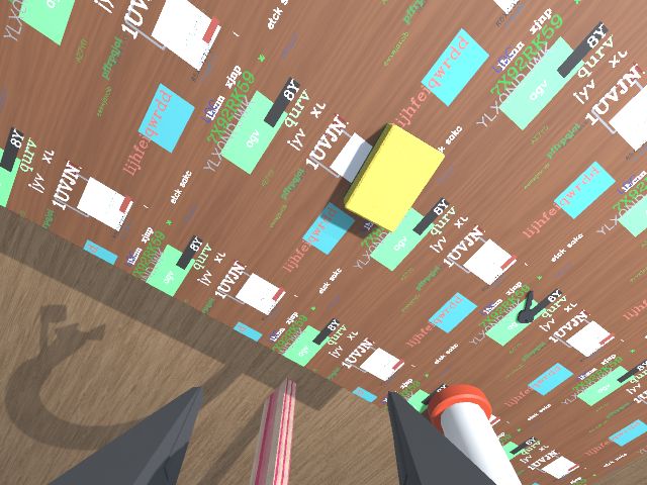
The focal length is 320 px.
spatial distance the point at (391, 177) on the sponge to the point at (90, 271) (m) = 1.58
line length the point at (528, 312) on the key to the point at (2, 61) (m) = 0.64
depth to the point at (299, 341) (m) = 0.44
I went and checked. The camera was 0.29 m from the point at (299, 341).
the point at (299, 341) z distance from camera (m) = 0.29
